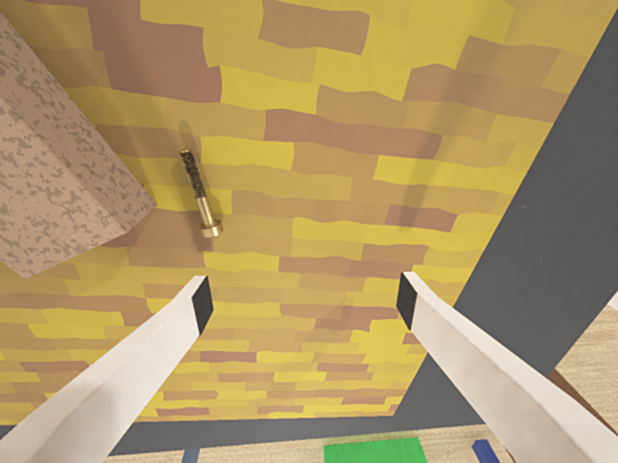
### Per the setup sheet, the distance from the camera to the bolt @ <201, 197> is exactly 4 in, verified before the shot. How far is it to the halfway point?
2 in

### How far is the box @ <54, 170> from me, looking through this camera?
3 in

